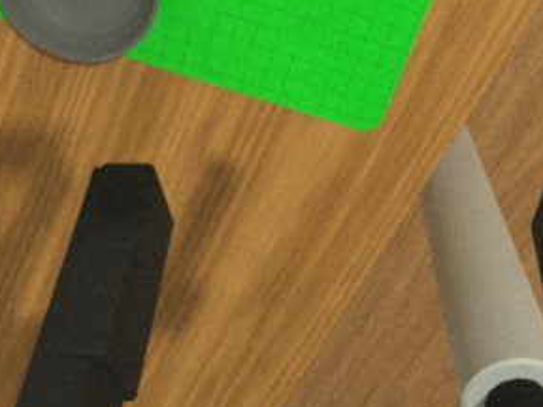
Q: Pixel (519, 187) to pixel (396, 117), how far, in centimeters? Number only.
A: 86.8
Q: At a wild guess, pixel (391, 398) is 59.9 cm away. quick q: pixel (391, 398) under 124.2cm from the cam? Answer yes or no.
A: no
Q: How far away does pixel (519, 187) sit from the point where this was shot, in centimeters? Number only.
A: 122.4
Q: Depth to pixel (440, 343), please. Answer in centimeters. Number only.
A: 144.1
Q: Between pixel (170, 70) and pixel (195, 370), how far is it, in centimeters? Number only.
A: 26.6
